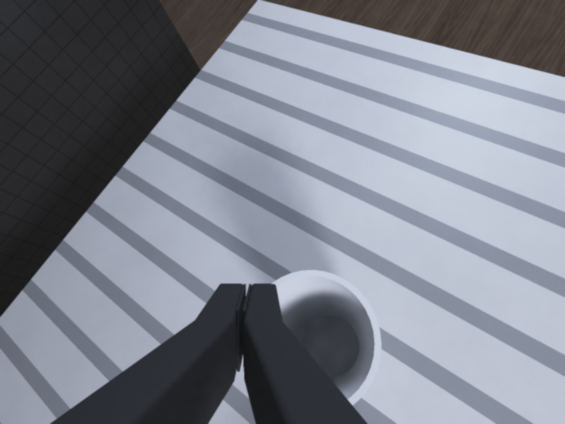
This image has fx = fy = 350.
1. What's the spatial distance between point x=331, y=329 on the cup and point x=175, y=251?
6 in.
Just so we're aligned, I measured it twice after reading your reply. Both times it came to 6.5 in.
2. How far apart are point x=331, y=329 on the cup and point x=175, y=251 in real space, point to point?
6.5 in.
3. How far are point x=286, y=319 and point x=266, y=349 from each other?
6.5 in.
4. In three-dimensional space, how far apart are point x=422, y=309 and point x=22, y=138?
24 in.
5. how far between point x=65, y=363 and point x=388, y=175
13.5 in.
